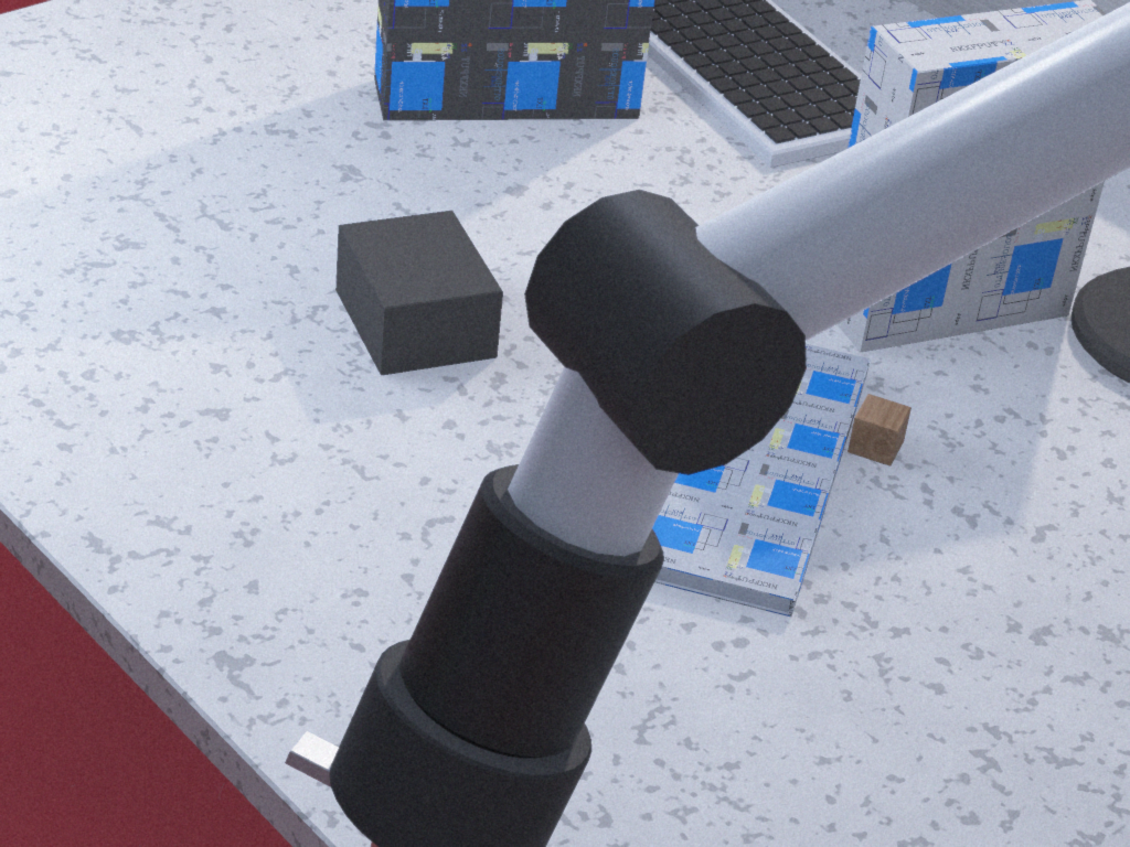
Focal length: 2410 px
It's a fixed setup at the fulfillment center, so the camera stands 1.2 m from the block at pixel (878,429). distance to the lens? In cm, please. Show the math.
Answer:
Depth = 120.0 cm, as given
Answer: 120.0 cm
